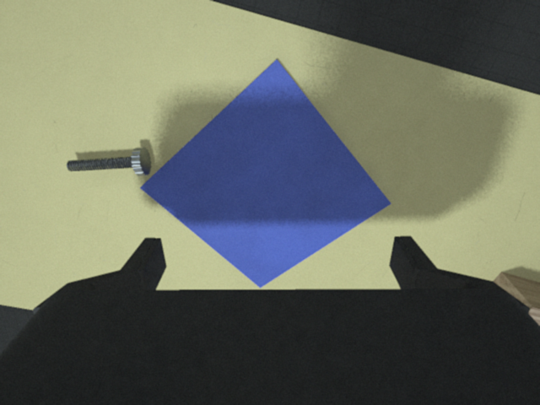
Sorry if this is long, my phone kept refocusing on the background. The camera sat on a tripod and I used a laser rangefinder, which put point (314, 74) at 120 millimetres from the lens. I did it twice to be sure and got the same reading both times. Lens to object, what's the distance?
120 millimetres
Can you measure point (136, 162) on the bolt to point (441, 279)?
116 millimetres
